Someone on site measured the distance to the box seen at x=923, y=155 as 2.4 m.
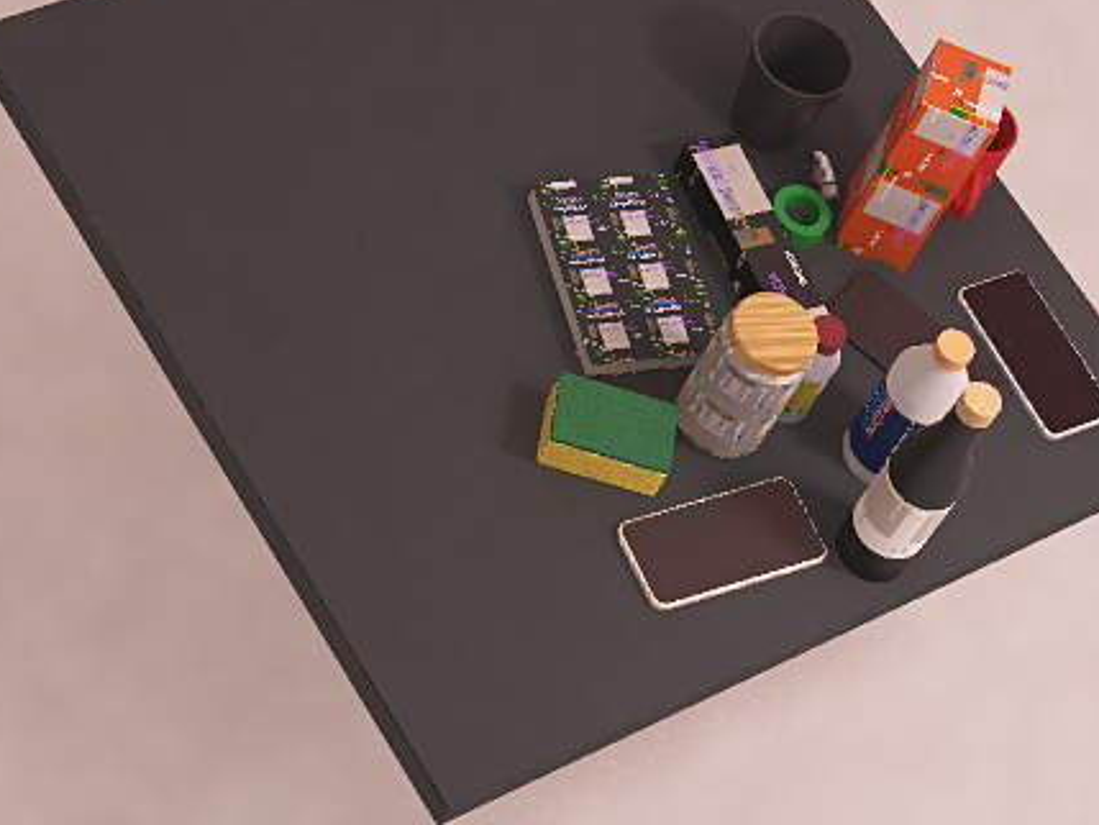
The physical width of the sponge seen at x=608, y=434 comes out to 0.06 m.
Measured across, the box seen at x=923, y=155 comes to 0.06 m.
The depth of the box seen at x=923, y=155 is 2.4 m.
